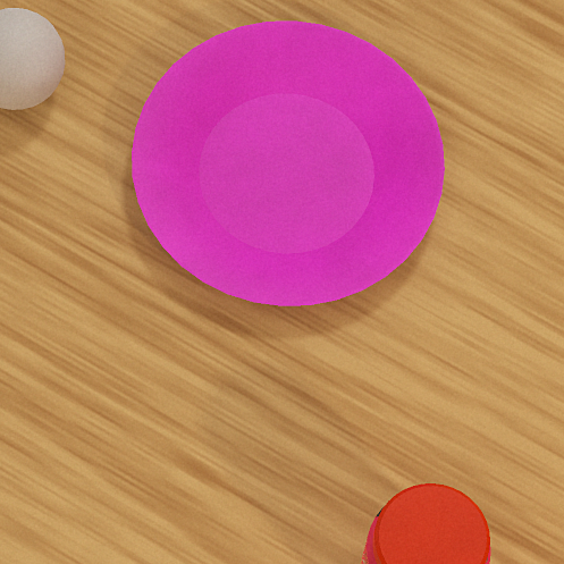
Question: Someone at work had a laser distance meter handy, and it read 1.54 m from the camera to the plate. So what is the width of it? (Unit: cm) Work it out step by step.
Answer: Depth = 154.0 cm (as stated)
Opposite edges: (133, 171), (442, 155)
Apparent size = sqrt((442 - 133)^2 + (171 - 155)^2) = 309 px
Focal length ≈ 2730 px
True size = depth * apparent size / focal length = 154.0 * 309 / 2730 = 17.4 cm
